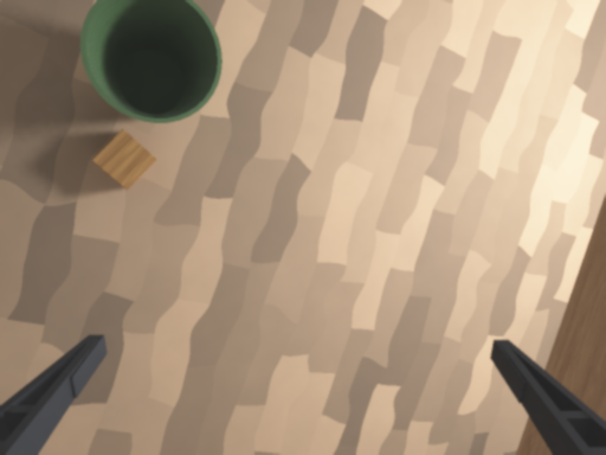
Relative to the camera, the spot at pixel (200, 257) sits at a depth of 422mm.
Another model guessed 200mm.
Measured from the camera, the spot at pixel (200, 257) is 422mm away.
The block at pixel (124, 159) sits 356mm from the camera.
